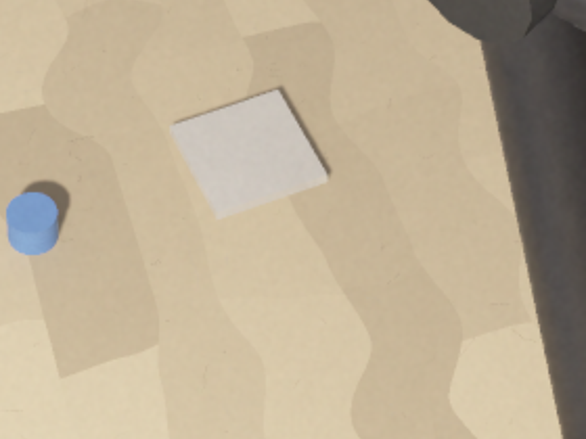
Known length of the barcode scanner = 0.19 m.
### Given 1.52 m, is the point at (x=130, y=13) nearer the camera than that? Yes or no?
no

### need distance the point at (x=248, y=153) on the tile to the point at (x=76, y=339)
around 0.16 m

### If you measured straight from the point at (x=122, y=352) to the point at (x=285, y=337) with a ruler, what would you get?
around 0.09 m

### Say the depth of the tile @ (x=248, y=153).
around 1.86 m

